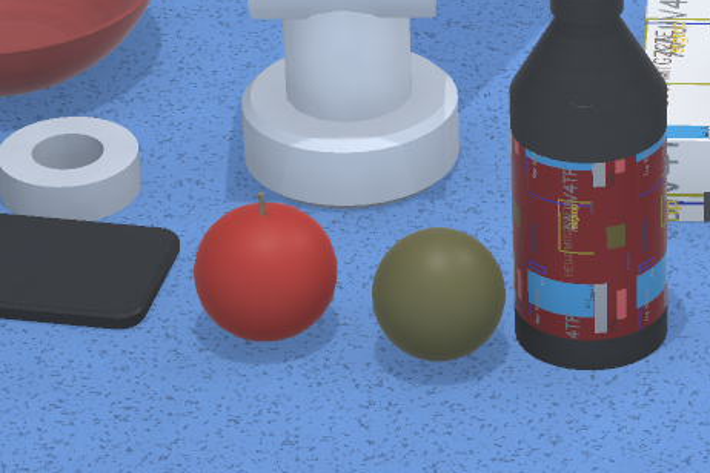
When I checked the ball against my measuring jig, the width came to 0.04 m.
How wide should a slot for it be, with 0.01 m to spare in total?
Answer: 0.05 m
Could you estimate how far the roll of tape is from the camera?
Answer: about 1.39 m
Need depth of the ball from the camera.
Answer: about 1.28 m
